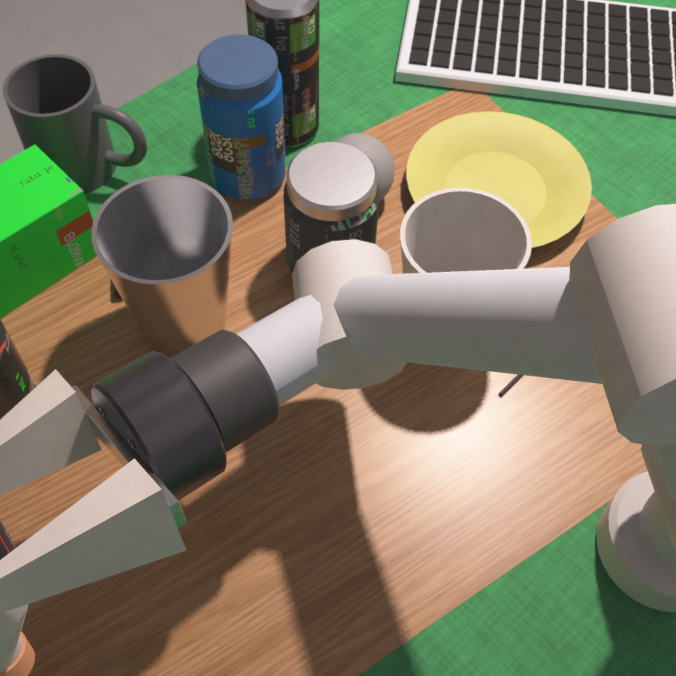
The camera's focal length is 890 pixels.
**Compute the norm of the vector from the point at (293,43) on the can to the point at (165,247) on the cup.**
17.5 cm or so.

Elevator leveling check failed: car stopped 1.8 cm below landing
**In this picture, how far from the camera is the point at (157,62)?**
The camera is 205.3 cm from the point at (157,62).

